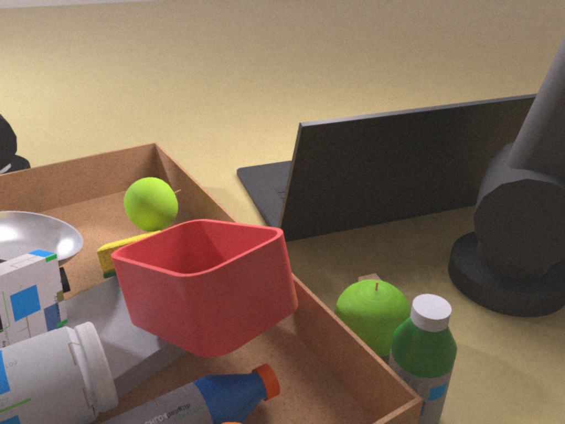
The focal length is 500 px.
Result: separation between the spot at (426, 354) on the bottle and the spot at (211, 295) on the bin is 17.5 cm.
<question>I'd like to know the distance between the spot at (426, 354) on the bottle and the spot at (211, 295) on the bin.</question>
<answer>17.5 cm</answer>
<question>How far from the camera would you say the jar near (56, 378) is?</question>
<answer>around 37.3 cm</answer>
